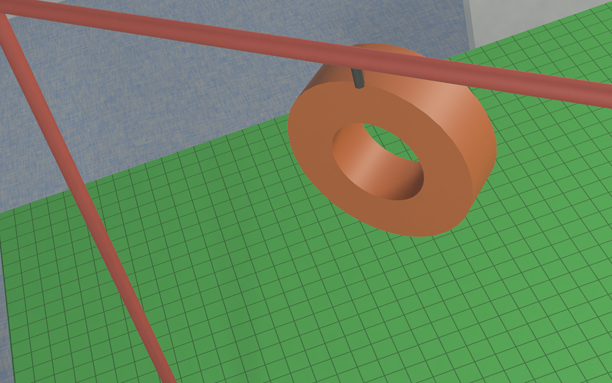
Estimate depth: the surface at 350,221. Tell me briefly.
About 90.7 centimetres.
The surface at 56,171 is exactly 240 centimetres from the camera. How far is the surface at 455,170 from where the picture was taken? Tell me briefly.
The camera is 34.2 centimetres from the surface at 455,170.
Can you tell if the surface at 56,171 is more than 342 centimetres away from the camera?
no
